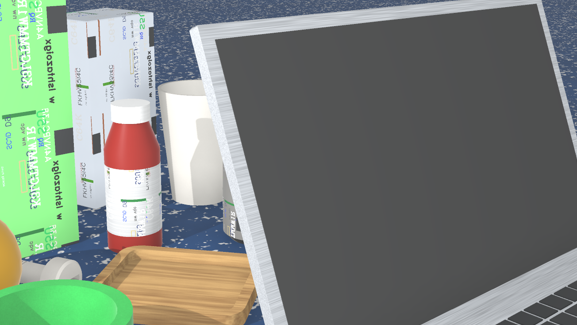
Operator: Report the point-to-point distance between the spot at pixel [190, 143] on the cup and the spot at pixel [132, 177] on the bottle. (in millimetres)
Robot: Approximately 116 millimeters.
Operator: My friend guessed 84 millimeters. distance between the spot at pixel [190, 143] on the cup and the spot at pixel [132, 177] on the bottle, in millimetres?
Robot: Approximately 116 millimeters.
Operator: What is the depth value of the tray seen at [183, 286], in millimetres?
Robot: Approximately 607 millimeters.
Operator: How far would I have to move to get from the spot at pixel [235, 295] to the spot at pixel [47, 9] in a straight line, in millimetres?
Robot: Approximately 252 millimeters.
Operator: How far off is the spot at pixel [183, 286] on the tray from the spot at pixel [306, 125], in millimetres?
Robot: Approximately 184 millimeters.
